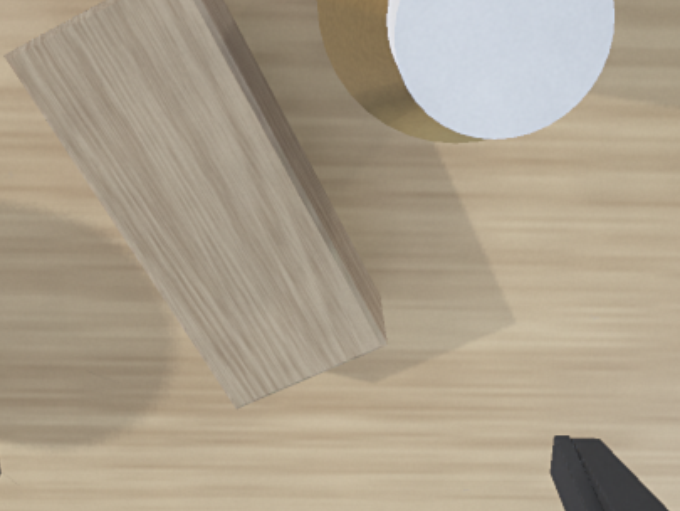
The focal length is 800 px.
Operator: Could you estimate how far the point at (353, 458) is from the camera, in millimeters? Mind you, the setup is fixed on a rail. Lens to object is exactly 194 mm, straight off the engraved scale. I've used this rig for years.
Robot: 194
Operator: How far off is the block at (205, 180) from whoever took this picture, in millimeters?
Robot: 140
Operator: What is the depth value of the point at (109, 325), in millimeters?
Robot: 177
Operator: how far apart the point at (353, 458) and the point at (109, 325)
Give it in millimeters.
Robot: 66
